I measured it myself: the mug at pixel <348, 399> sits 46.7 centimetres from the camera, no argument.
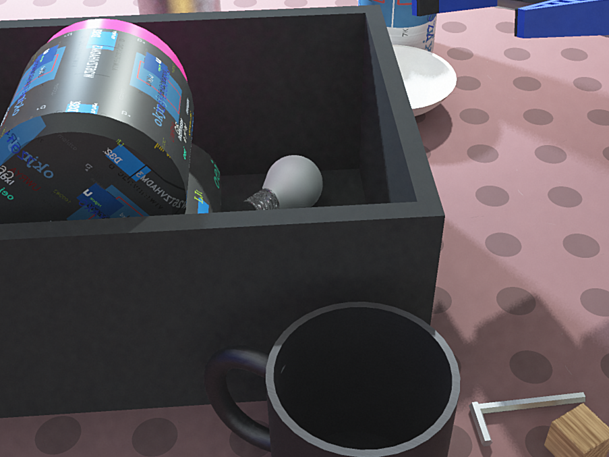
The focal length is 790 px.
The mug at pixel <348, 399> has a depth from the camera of 46.7 centimetres.
